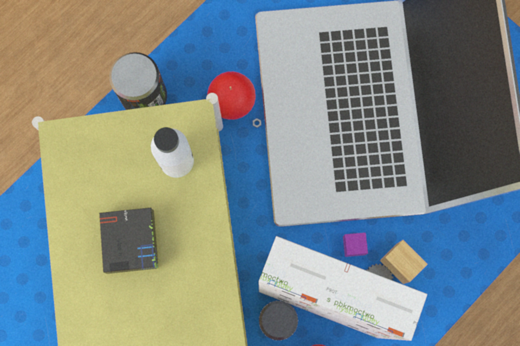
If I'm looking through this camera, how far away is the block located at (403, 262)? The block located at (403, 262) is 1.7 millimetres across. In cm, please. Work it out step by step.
1.7 millimetres can't be right, so I'll go by the picture.
True size ~ 5.2 cm
Opposite edges: (390, 249), (416, 275)
Size in pixels = sqrt((416 - 390)**2 + (275 - 249)**2) = 37 px
Focal length ~ 800 px
Depth = focal length * true size / size in pixels = 800 * 5.2 / 37 = 112.4 cm
